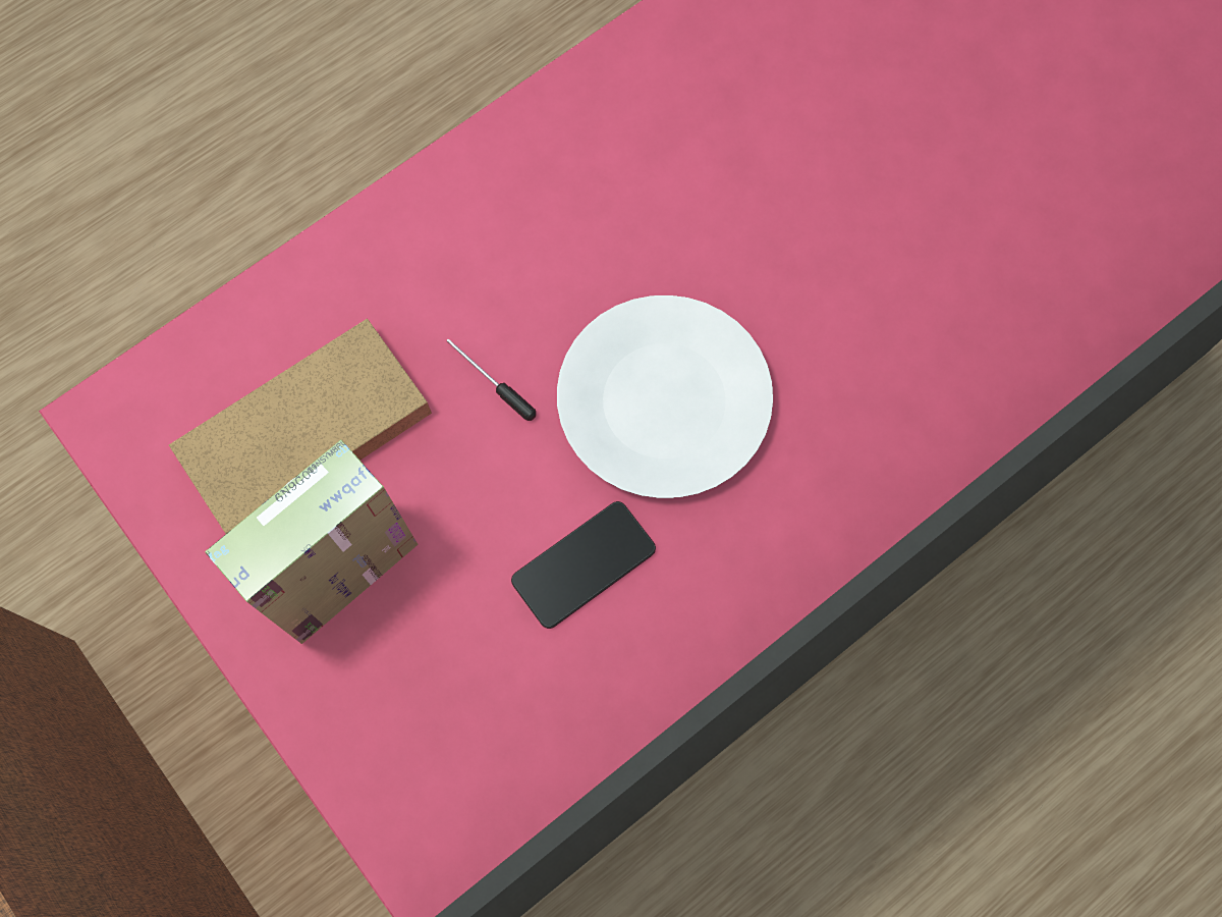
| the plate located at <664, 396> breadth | 24 centimeters |
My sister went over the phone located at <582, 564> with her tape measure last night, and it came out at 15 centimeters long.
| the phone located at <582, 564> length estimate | 15 centimeters |
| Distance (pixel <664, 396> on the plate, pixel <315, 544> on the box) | 46 centimeters |
